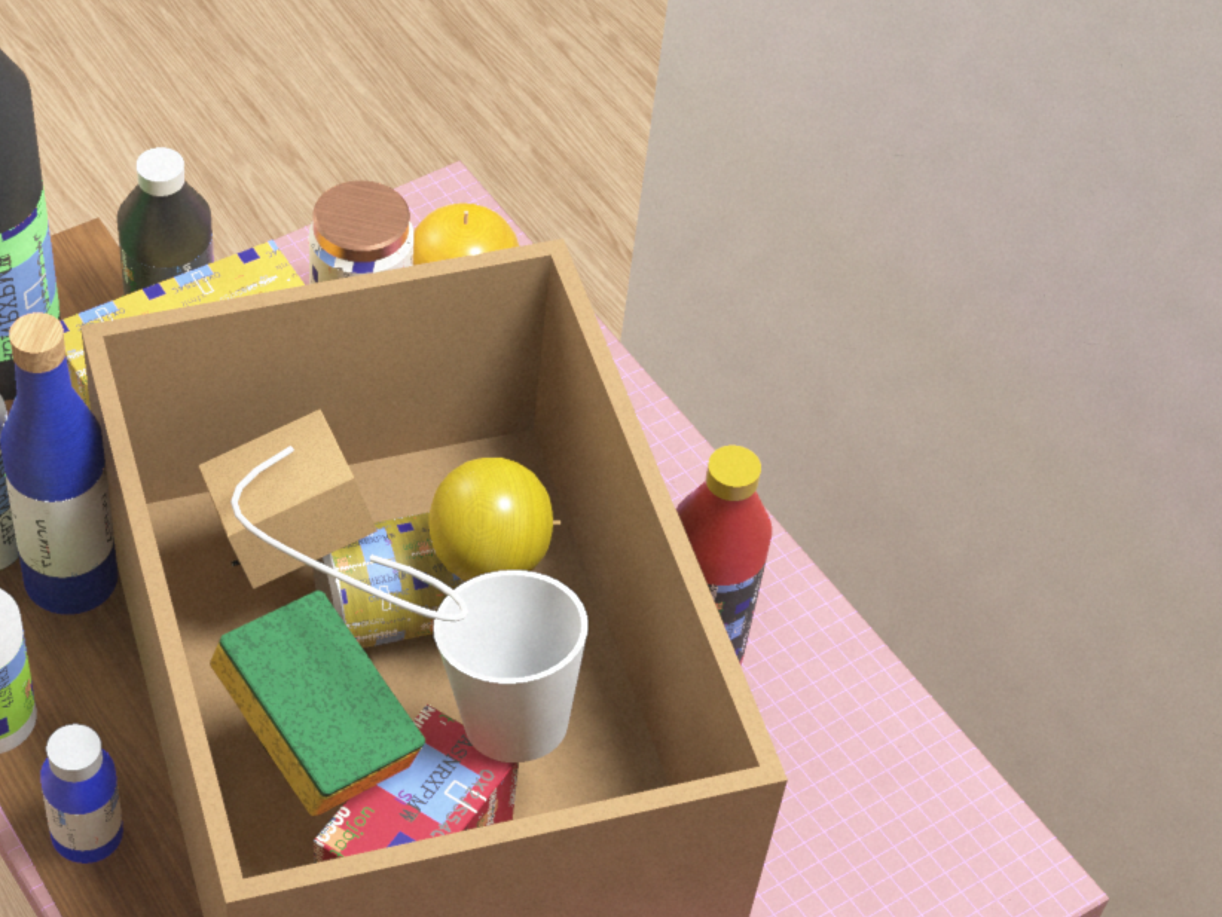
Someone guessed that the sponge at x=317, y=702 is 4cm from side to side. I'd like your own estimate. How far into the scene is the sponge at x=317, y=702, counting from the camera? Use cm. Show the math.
Real size: about 7.8 cm
Edges: (260, 738), (372, 662)
Apparent size = sqrt((372 - 260)^2 + (738 - 662)^2) = 135 px
Focal length: about 2510 px
Distance from the camera = focal length * real size / apparent size = 2510 * 7.8 / 135 = 145.0 cm
